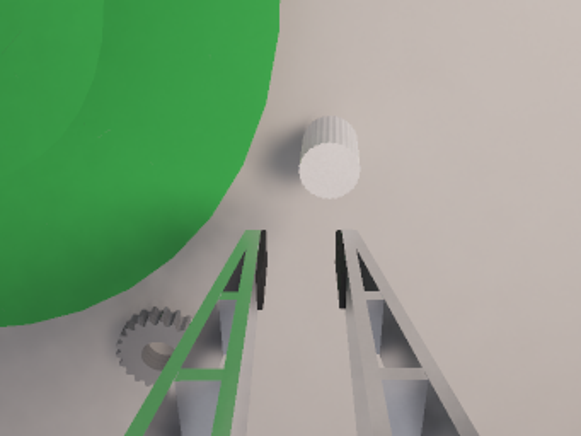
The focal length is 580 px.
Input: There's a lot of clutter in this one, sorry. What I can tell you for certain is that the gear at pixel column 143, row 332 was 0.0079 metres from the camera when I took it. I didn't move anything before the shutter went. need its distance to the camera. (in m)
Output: It looks closer to 0.207 metres, so I'd double-check that 0.0079 metres.
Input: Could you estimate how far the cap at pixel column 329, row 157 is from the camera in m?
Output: 0.156 metres
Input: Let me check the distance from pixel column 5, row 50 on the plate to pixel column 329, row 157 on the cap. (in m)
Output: 0.098 metres
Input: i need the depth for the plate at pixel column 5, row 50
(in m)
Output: 0.167 metres
